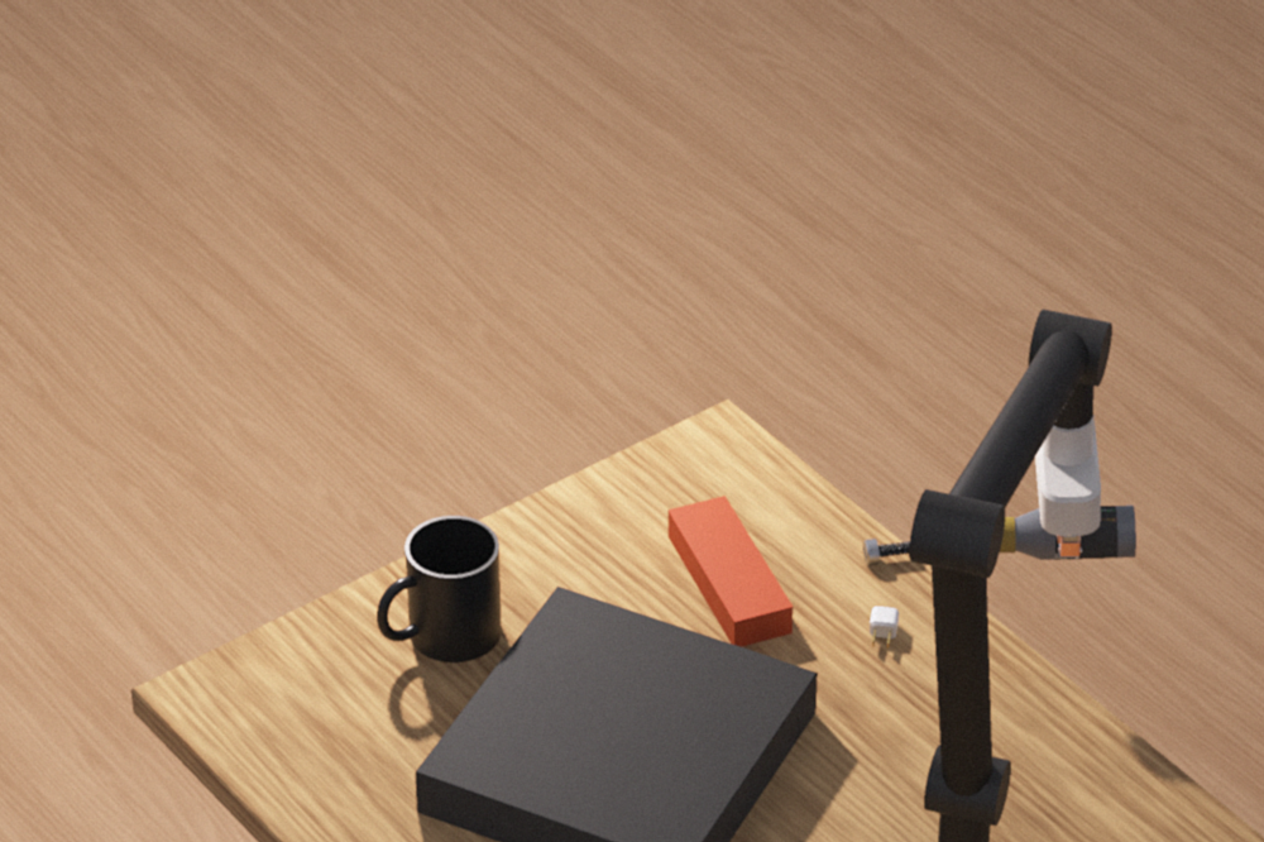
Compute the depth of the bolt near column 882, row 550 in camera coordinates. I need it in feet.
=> 11.6 ft, roughly.
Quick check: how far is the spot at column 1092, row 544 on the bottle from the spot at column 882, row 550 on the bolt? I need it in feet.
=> It comes to 0.8 ft.
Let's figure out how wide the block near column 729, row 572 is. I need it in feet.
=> 0.2 ft wide.
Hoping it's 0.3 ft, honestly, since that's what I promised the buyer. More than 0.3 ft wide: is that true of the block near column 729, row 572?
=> nope
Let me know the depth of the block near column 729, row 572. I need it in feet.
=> Somewhere near 11.4 ft.
